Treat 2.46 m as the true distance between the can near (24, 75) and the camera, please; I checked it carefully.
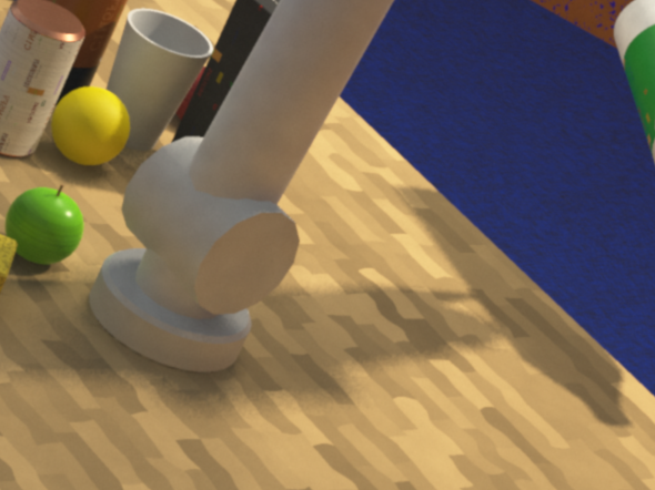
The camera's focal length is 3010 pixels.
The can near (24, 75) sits 2.46 m from the camera.
